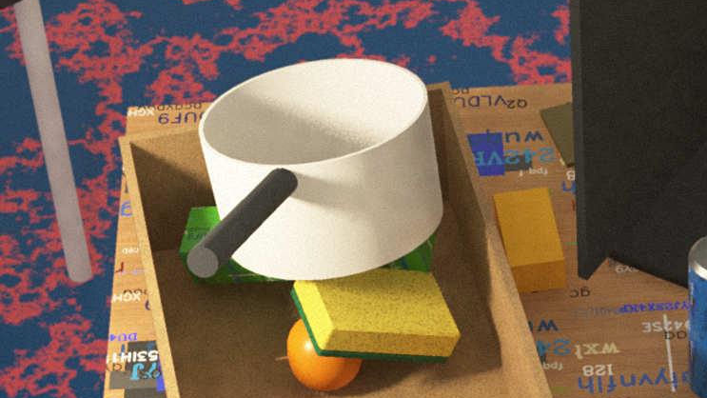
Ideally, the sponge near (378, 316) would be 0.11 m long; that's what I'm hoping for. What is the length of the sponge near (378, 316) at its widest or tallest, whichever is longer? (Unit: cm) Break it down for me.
Distance ≈ 212.8 cm
Edges: (298, 309), (452, 317)
Apparent size = sqrt((452 - 298)^2 + (317 - 309)^2) = 154 px
Focal length ≈ 2860 px
Real size = distance * apparent size / focal length = 212.8 * 154 / 2860 = 11.5 cm
